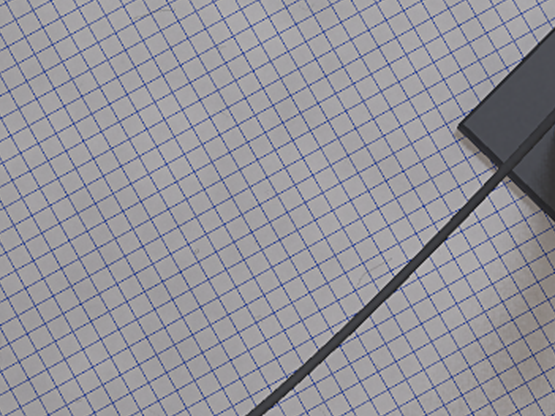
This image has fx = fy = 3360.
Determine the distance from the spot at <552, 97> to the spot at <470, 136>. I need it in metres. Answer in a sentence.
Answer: Measured point to point, the spot at <552, 97> and the spot at <470, 136> are 0.05m apart.
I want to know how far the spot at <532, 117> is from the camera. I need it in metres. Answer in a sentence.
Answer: The distance from the camera to the spot at <532, 117> is 1.77m.
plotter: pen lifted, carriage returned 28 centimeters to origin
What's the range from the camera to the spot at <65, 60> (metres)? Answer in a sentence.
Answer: The depth at the spot at <65, 60> is 1.79m.
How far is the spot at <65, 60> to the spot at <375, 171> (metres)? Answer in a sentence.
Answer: The spot at <65, 60> and the spot at <375, 171> are 0.18m apart.
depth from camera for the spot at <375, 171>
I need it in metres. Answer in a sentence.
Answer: In camera coordinates, the spot at <375, 171> has a depth of 1.78m.
